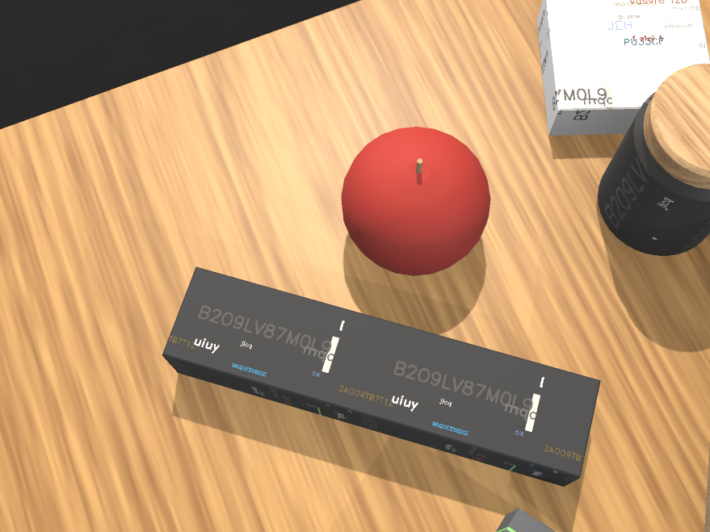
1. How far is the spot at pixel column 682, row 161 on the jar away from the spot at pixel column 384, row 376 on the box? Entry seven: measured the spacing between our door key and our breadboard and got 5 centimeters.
16 centimeters
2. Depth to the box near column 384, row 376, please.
41 centimeters
